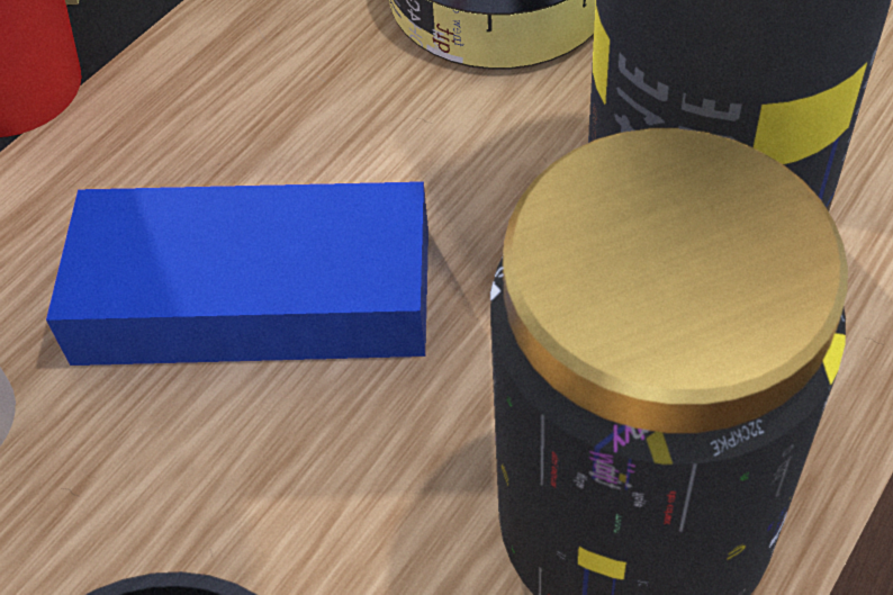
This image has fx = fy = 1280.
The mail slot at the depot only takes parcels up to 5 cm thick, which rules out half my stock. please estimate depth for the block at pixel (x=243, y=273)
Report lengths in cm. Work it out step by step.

Real size ≈ 10.9 cm
Edge pixels: (56, 277), (426, 269)
Apparent size = √((426 - 56)² + (277 - 269)²) = 370 px
Distance = focal length · real size / apparent size = 1280 · 10.9 / 370 = 37.7 cm
